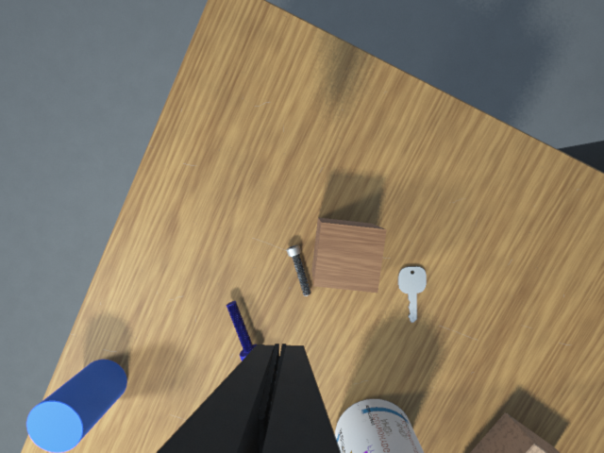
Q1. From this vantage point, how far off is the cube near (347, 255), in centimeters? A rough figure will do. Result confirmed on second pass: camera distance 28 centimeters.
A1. That's 28 centimeters.

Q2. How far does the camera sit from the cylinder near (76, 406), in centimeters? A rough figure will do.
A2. It's 29 centimeters away.

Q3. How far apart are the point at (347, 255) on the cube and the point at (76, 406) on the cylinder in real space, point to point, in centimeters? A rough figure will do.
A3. I get 31 centimeters.

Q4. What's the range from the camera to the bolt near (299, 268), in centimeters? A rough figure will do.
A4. It's 33 centimeters away.

